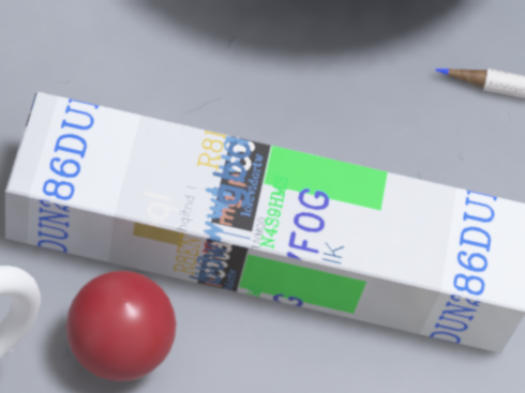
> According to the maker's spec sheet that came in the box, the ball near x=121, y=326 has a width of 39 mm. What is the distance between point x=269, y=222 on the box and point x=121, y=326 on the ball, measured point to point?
70 mm
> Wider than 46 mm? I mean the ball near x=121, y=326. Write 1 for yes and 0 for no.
0
